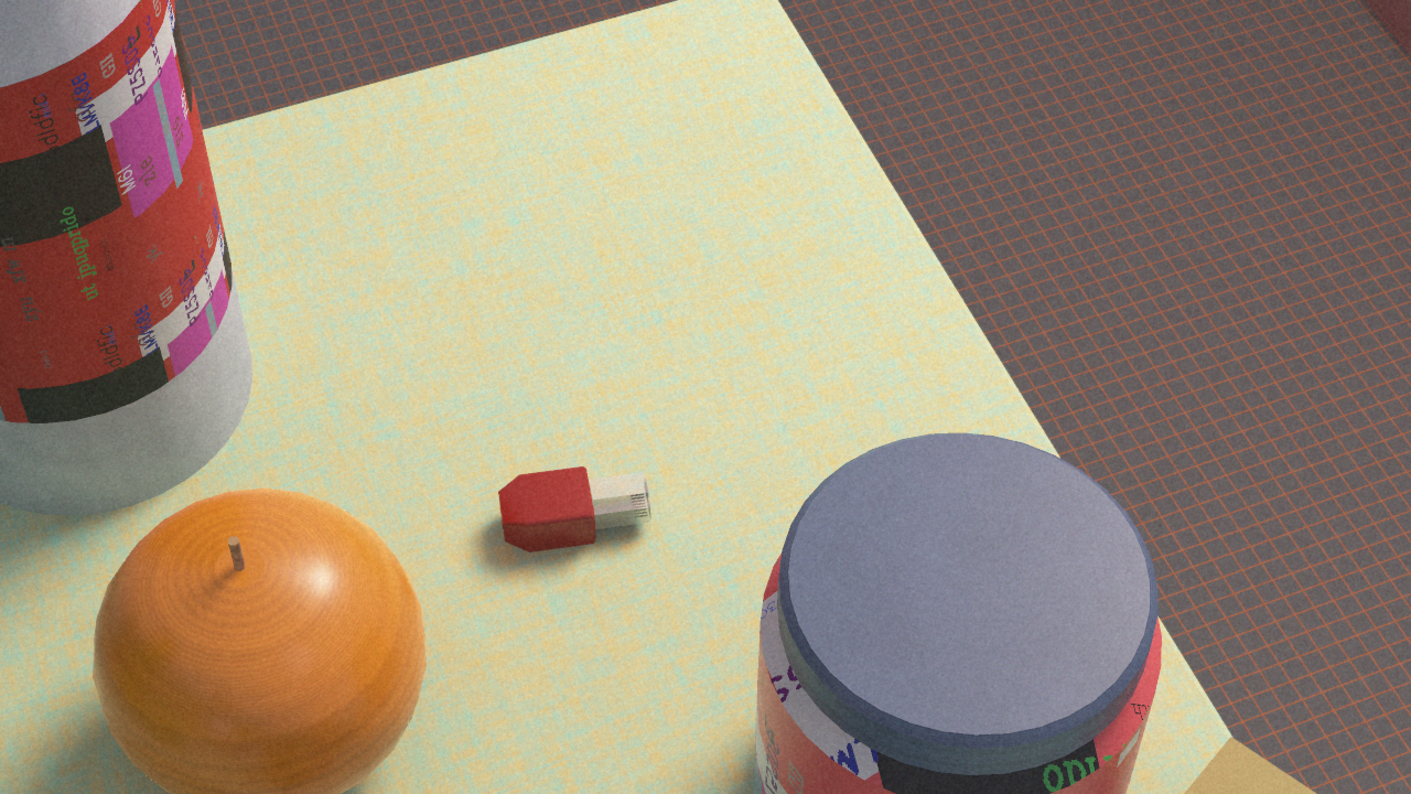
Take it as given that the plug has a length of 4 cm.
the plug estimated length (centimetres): 4
